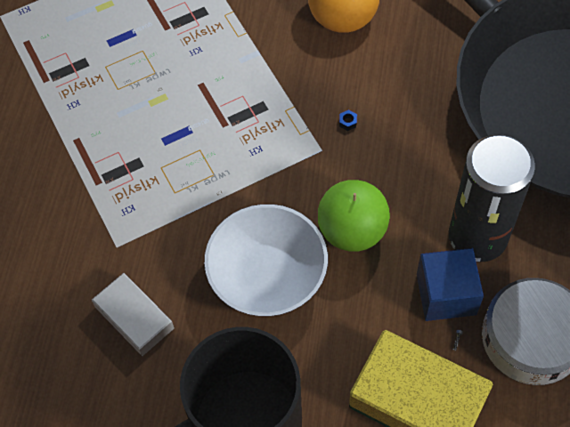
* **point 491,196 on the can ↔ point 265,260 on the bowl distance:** 22 centimetres
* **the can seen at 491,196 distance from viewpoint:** 81 centimetres
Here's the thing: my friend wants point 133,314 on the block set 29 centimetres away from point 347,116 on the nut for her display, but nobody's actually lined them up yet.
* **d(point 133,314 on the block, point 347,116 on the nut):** 28 centimetres
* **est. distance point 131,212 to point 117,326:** 12 centimetres
